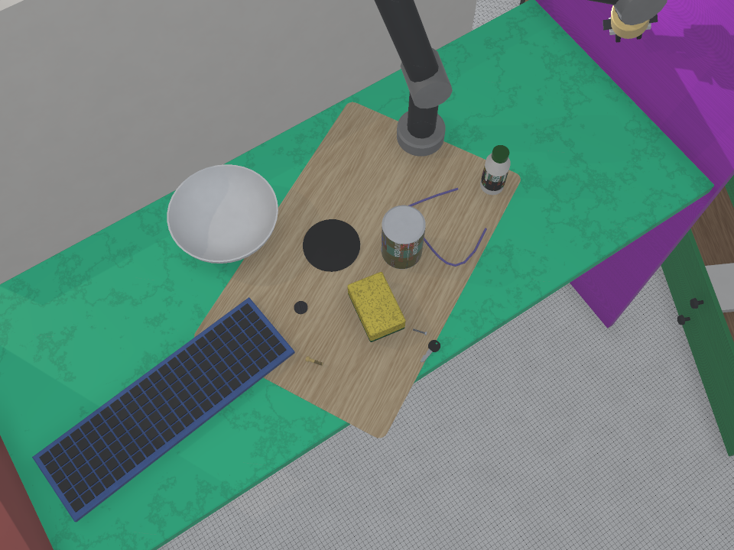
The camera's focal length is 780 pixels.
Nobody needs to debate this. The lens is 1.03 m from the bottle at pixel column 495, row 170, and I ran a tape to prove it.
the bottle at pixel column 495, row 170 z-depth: 1.03 m
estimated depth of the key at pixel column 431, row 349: 0.99 m
